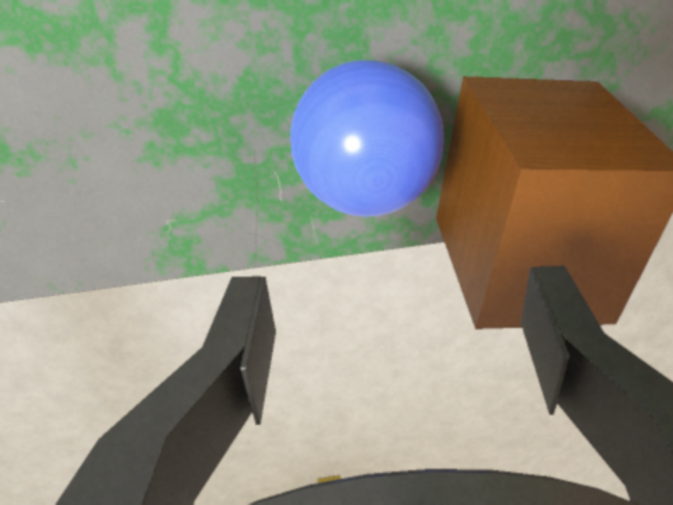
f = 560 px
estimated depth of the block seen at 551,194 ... 17.6 centimeters.
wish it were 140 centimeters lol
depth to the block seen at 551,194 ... 17.6 centimeters.
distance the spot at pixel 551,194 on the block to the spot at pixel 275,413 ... 168.4 centimeters.
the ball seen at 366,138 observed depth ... 18.2 centimeters.
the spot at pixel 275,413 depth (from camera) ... 175.9 centimeters.
